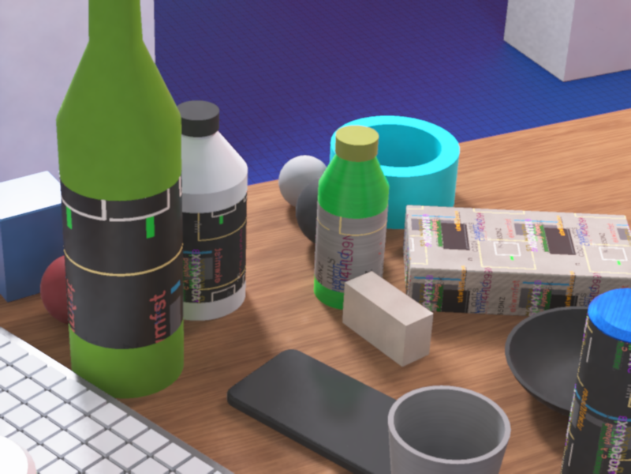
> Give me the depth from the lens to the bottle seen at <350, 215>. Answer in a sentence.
I'd say 97.8 centimeters.
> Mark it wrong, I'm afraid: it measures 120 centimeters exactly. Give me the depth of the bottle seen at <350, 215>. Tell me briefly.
120 centimeters.
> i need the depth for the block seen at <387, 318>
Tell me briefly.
Depth: 117.8 centimeters.
